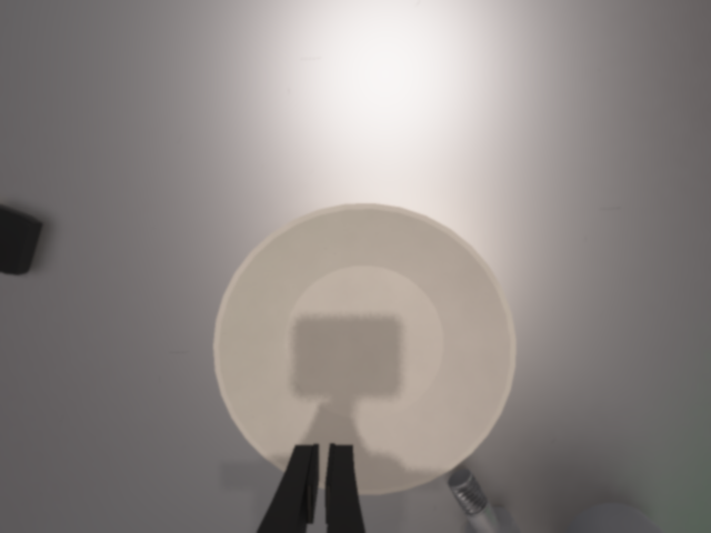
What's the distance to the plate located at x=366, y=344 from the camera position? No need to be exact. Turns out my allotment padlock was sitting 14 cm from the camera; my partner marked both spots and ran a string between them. 29 cm.
